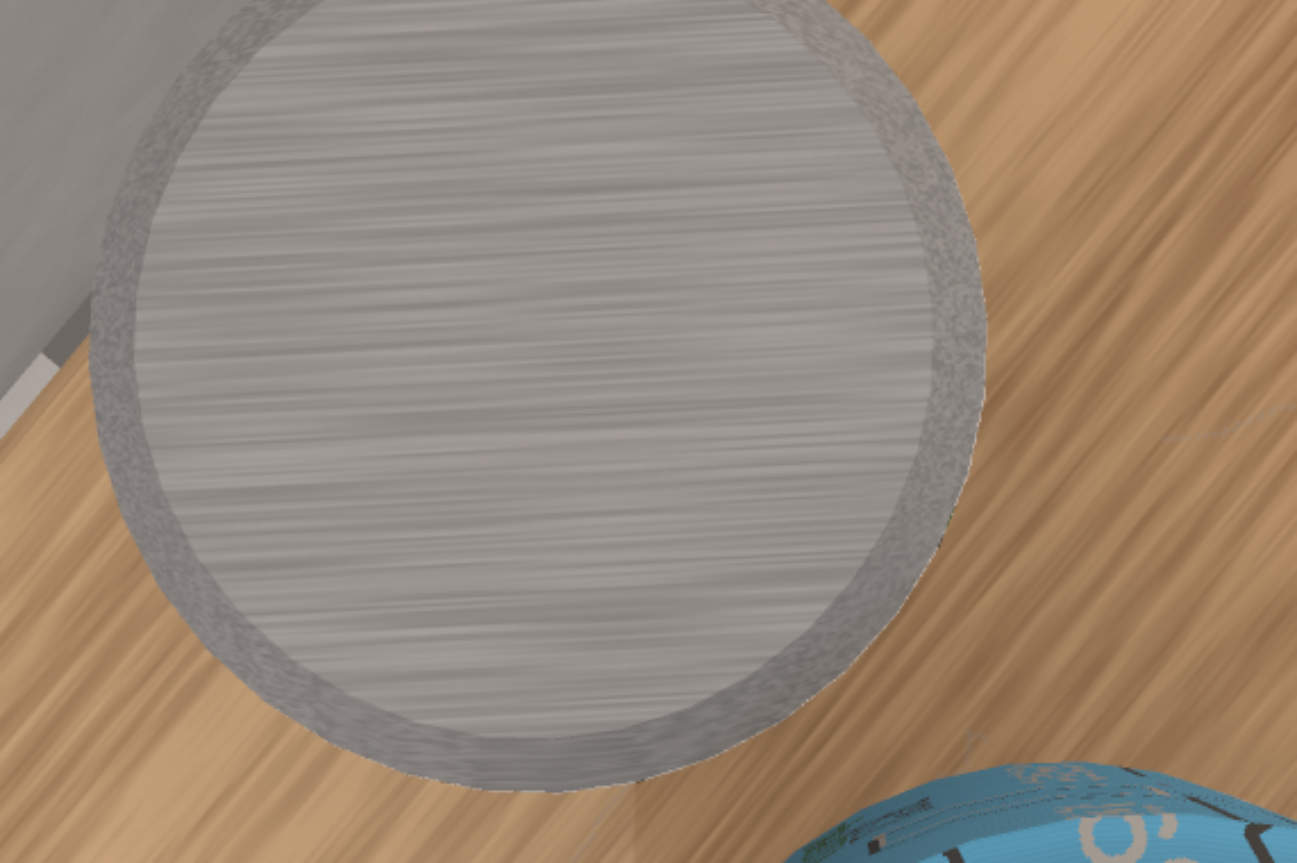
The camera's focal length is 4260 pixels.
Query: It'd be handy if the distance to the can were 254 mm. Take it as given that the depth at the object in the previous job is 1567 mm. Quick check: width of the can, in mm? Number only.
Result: 65
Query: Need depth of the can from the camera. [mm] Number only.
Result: 309
